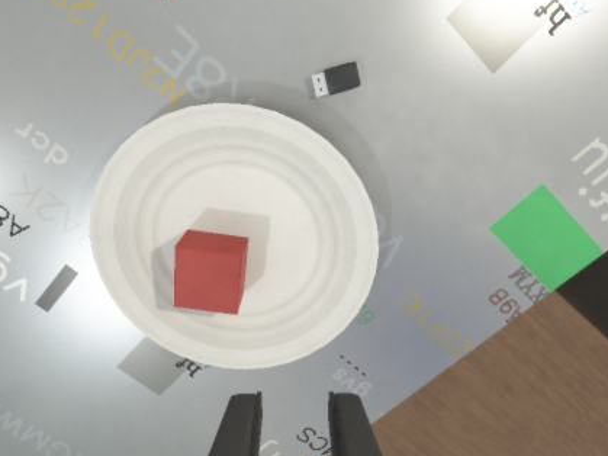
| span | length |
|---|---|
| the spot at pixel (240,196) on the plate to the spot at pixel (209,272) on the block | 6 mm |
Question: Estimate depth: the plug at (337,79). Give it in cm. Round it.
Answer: 28 centimeters

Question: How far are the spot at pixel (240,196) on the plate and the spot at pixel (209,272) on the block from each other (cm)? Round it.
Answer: About 6 centimeters, going by the photo. Is 6 mm a typo?

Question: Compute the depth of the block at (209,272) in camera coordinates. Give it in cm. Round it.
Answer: 29 centimeters

